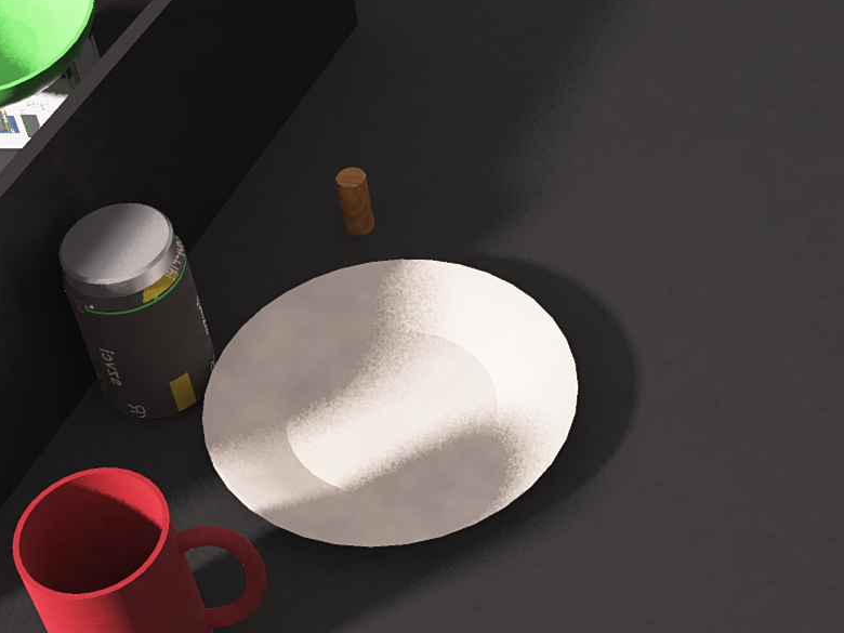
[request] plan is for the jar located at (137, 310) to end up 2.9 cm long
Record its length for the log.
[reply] Approx. 13.1 cm.
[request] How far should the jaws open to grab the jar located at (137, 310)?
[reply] Approx. 6.9 cm.
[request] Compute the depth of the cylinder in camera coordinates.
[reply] Approx. 103.5 cm.
